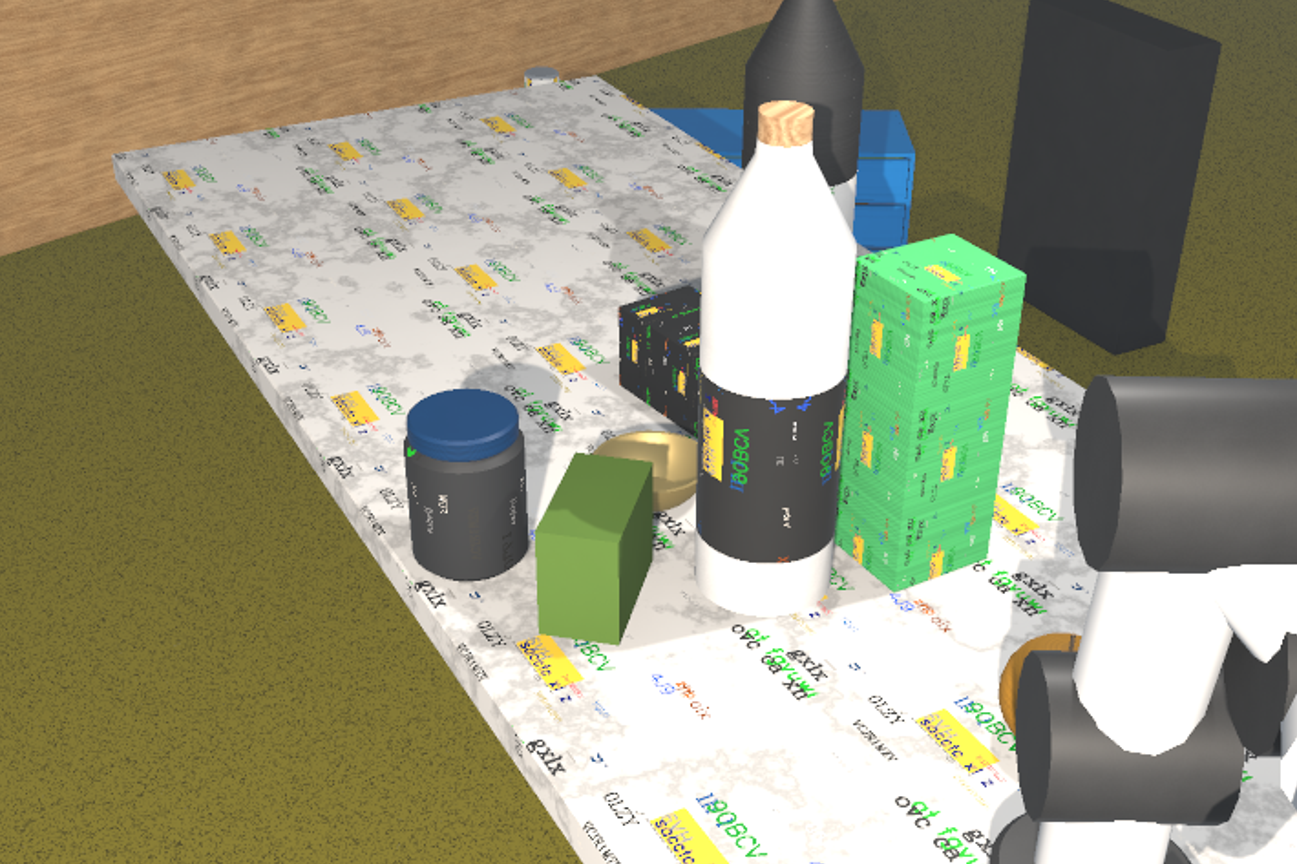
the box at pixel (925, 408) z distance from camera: 0.967 meters
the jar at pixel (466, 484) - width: 0.072 meters
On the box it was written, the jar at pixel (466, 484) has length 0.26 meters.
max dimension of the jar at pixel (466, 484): 0.26 meters
